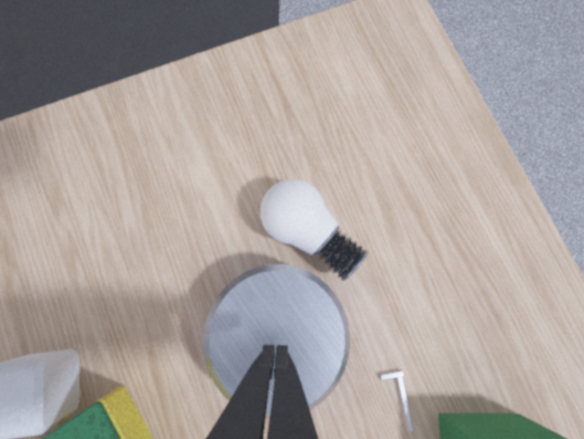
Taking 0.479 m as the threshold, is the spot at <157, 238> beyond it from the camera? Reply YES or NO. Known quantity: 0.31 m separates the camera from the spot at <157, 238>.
NO.
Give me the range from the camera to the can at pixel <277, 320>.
0.263 m.
